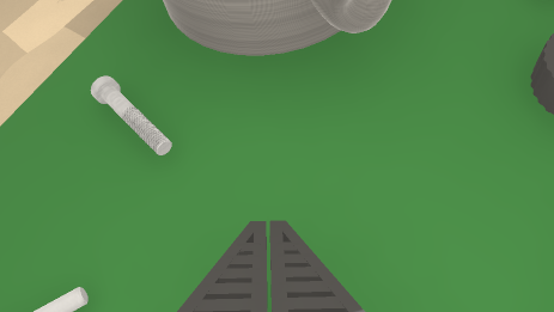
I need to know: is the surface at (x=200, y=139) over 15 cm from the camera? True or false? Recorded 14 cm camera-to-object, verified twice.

false

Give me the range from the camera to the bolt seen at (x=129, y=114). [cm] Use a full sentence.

The camera sees the bolt seen at (x=129, y=114) at a depth of 14 cm.

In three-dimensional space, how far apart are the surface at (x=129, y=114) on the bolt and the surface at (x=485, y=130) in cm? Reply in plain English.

Straight-line distance, the surface at (x=129, y=114) on the bolt to the surface at (x=485, y=130): 10.1 cm.

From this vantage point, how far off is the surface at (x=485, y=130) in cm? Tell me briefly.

The camera depth at the surface at (x=485, y=130) is 12.9 cm.

